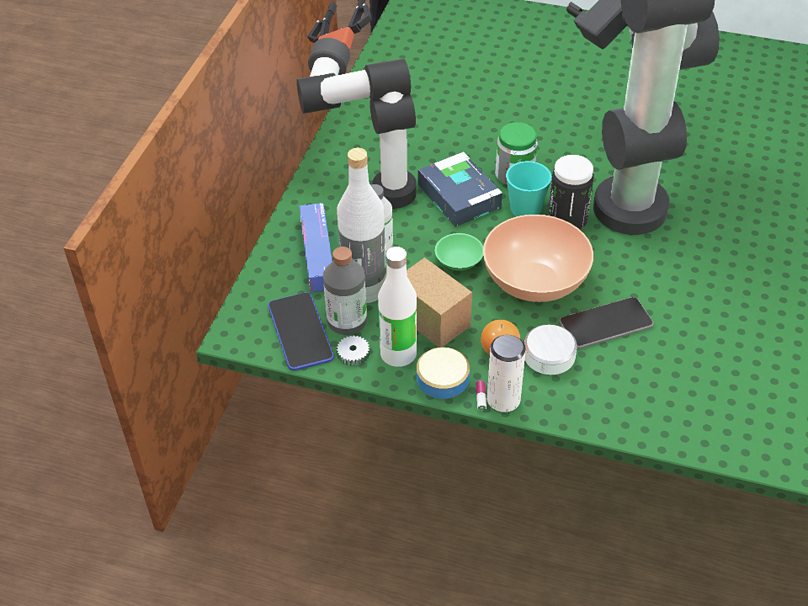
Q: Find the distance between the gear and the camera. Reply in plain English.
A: Its depth is about 1.9 metres.
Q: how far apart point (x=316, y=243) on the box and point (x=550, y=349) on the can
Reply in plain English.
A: approx 0.5 metres
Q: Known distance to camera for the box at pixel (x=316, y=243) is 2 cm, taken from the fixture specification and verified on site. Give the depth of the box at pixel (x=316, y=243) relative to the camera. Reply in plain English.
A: That 2 cm doesn't fit this picture. I'd estimate 2 metres.
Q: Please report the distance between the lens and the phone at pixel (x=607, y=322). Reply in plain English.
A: 1.9 metres, roughly.
